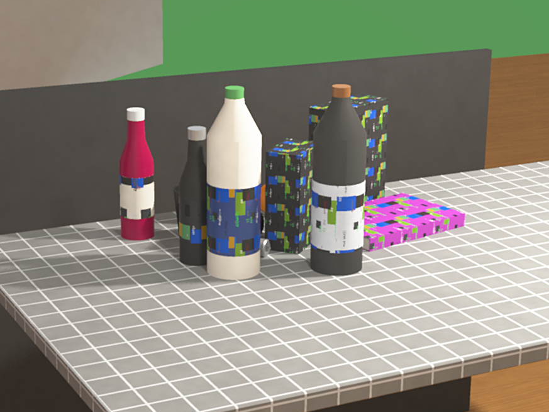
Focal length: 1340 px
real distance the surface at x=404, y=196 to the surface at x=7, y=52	4.39 m
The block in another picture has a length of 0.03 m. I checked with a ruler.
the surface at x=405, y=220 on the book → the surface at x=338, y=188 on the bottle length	0.3 m
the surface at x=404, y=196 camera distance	2.57 m
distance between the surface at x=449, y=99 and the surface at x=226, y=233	1.19 m
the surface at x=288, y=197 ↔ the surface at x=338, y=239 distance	0.14 m
